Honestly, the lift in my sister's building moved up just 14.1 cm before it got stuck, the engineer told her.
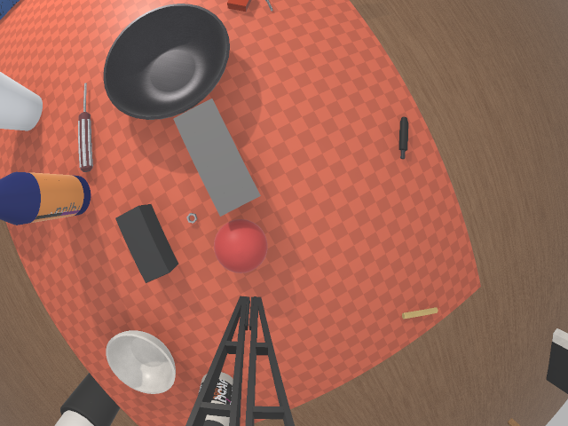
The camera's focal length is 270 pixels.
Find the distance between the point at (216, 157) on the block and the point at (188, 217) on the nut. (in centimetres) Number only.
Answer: 8.2
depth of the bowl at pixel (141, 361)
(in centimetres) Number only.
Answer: 27.3
